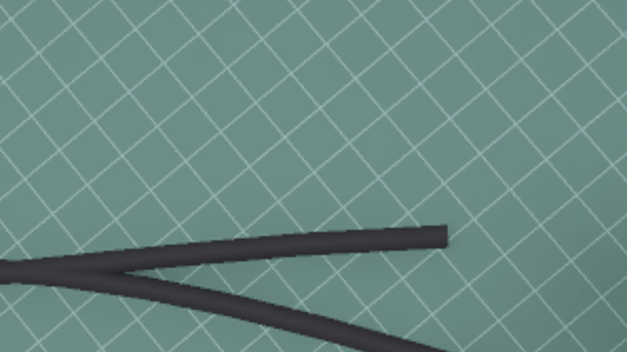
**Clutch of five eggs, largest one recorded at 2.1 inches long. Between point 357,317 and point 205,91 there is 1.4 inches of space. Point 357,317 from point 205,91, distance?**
1.4 inches

